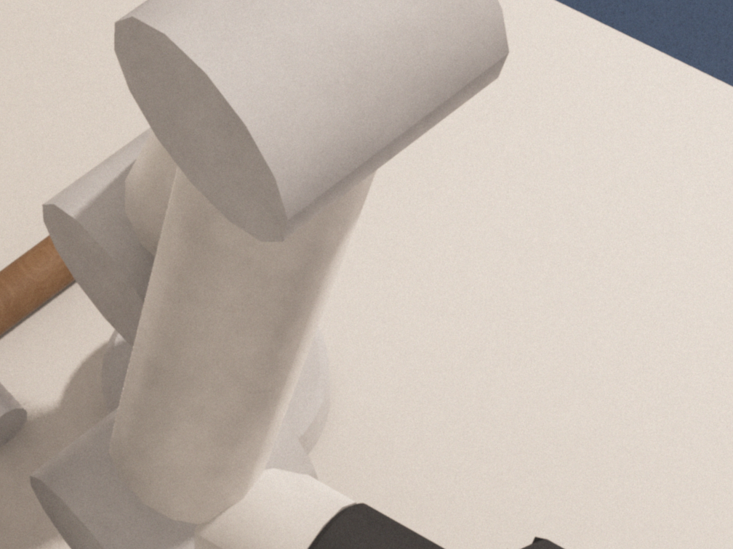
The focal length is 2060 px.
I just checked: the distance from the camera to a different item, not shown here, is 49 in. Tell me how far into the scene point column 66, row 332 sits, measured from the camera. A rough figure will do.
around 39 in

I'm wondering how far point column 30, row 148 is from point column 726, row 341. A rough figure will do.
around 14 in

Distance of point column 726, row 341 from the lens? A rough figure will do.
around 39 in

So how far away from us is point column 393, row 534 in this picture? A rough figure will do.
around 31 in

